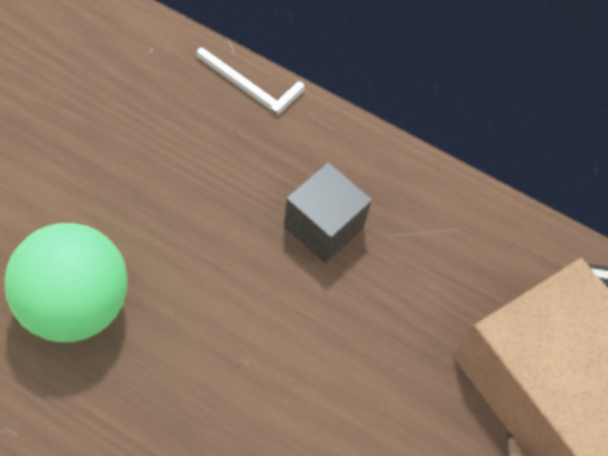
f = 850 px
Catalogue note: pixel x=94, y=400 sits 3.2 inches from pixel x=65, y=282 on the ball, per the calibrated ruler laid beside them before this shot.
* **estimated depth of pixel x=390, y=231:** 22.3 inches
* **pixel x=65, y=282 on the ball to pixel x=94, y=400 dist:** 3.2 inches
